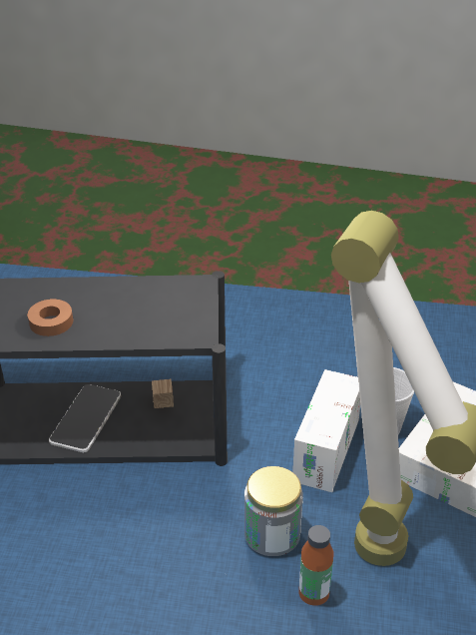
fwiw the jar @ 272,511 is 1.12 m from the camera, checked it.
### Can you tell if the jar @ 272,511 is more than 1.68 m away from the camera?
No.

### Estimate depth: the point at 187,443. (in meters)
Approx. 1.32 m.

